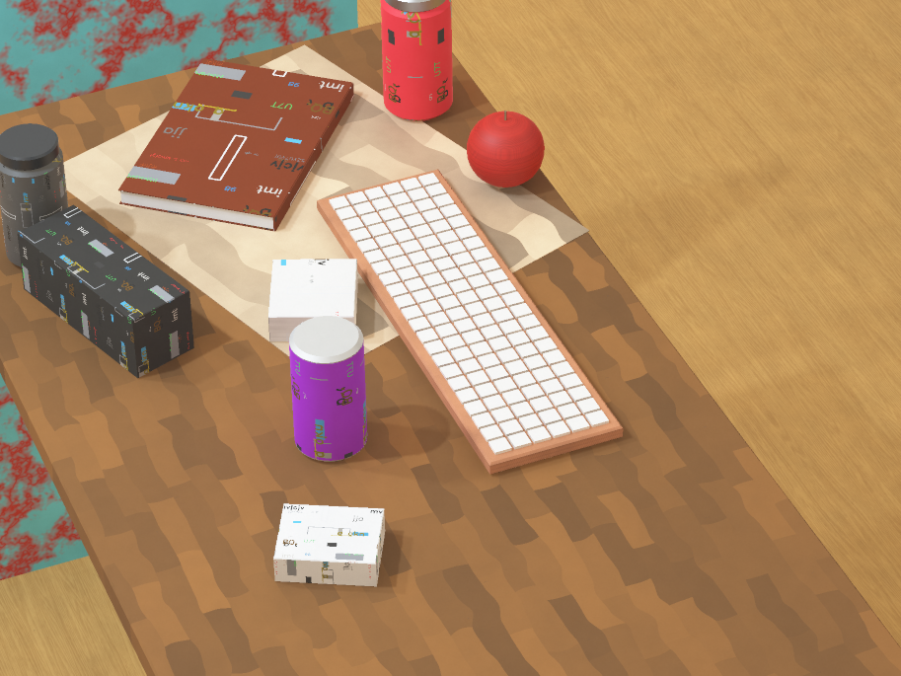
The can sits 2.92 metres from the camera.
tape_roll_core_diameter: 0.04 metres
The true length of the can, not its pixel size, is 0.13 metres.
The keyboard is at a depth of 3.1 metres.
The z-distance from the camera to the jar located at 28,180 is 3.15 metres.
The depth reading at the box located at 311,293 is 3.12 metres.
